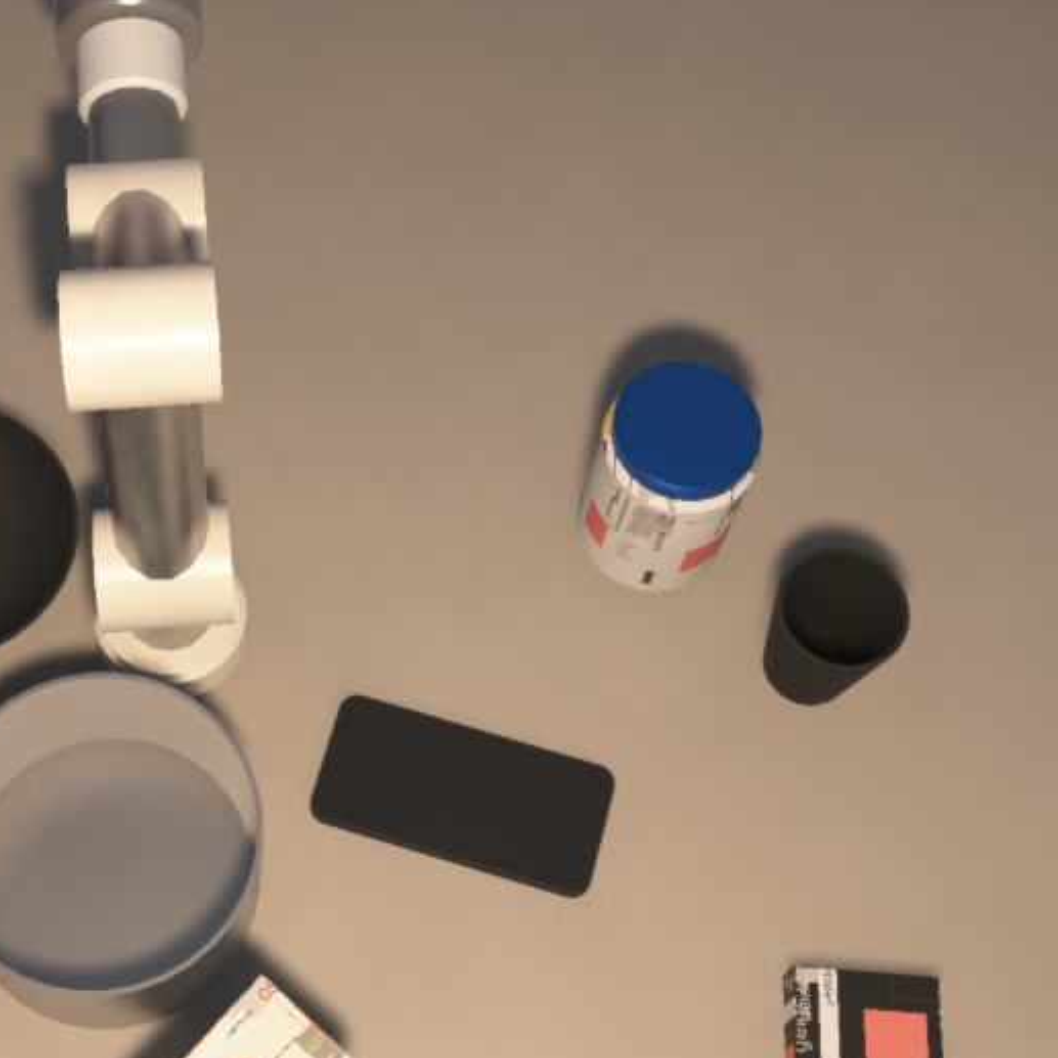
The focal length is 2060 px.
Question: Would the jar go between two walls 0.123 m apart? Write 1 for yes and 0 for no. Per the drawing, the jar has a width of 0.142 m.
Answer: 0

